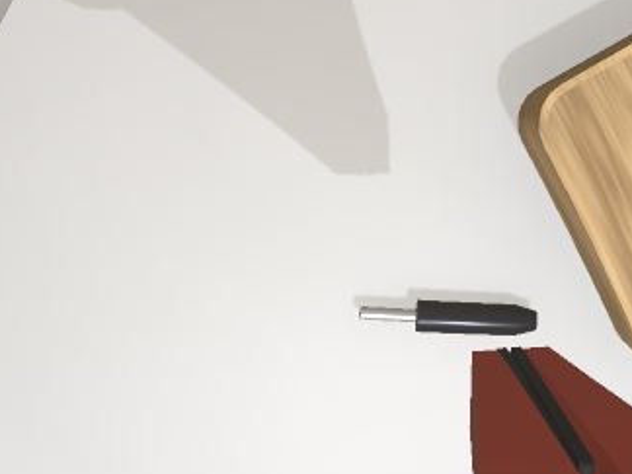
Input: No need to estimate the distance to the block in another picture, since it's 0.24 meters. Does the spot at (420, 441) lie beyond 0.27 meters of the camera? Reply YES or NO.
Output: NO.
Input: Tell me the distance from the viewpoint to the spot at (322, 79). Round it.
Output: 0.19 meters.
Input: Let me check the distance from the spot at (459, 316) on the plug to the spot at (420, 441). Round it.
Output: 0.05 meters.
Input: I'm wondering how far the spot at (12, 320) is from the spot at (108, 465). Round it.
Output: 0.06 meters.
